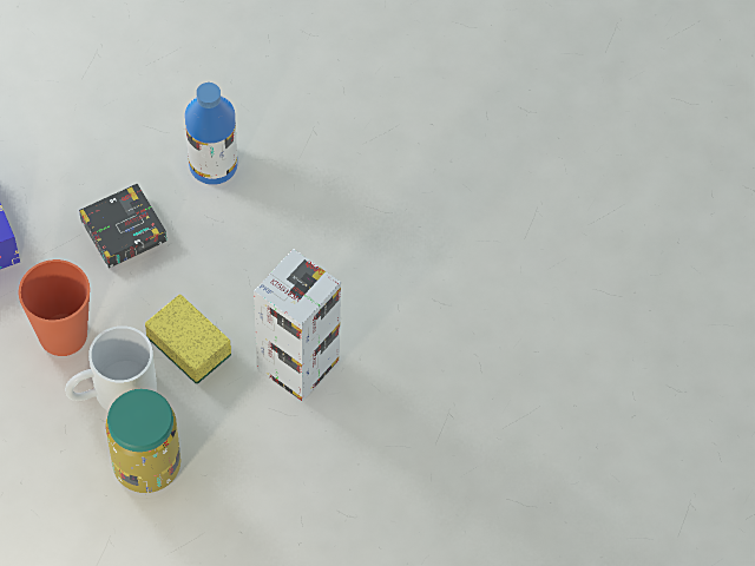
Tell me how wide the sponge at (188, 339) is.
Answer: ~0.07 m
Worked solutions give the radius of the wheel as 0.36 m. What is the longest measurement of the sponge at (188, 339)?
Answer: ~0.1 m
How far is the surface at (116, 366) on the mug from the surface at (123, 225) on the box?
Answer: ~0.19 m
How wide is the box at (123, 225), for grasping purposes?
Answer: ~0.08 m
